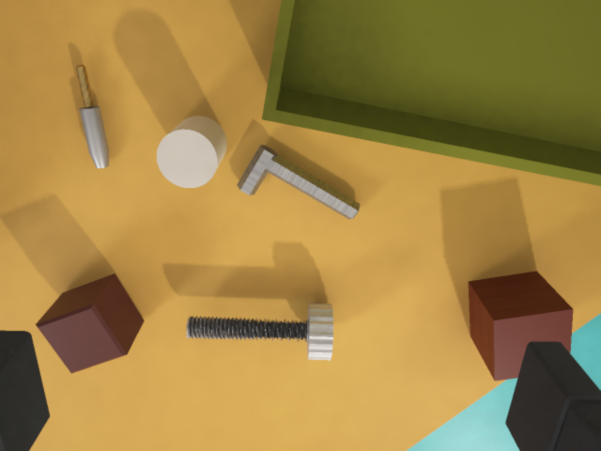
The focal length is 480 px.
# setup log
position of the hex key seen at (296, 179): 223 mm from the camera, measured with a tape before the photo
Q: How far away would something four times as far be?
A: 892 mm.
